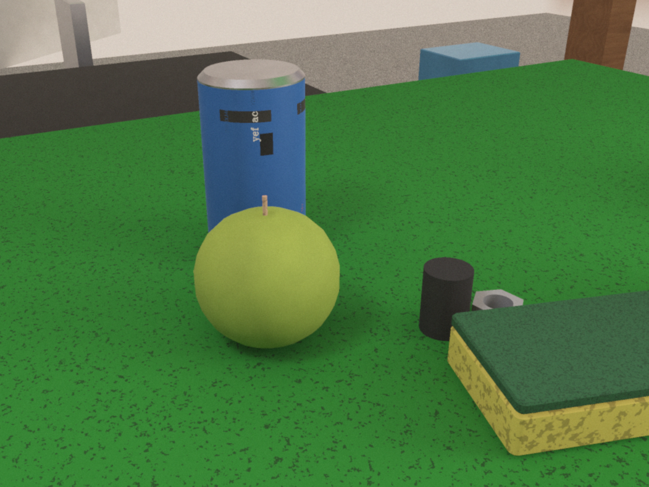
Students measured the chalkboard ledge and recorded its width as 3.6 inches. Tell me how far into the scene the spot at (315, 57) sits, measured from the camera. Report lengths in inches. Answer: 174.3 inches
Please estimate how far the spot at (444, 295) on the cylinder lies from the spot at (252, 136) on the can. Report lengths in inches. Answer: 5.6 inches
